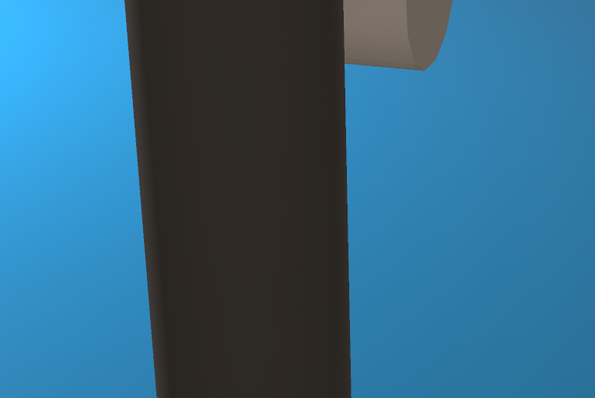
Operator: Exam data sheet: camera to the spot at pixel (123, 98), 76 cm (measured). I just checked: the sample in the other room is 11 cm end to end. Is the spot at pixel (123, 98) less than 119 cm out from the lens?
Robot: yep
